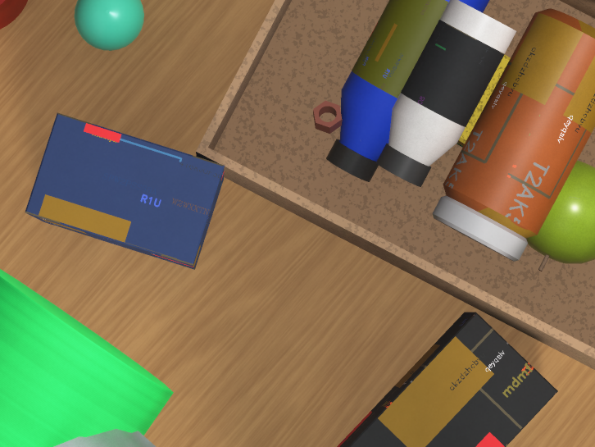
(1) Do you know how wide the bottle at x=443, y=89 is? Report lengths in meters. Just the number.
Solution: 0.04
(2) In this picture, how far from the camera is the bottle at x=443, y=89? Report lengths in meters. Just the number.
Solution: 1.46
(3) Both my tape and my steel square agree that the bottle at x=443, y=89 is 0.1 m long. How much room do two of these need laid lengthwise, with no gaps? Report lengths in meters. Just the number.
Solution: 0.2
